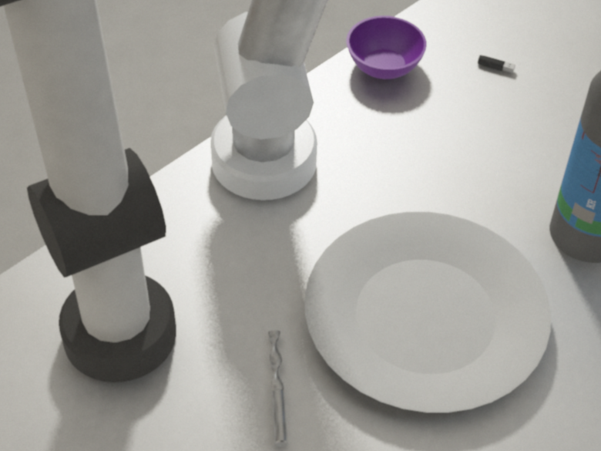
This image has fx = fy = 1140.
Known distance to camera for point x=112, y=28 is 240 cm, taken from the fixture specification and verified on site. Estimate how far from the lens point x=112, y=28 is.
That's 240 cm.
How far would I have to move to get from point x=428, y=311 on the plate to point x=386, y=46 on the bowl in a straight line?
I get 37.1 cm.
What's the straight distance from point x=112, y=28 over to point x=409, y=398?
159.3 cm
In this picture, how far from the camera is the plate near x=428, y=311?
That's 106.9 cm.
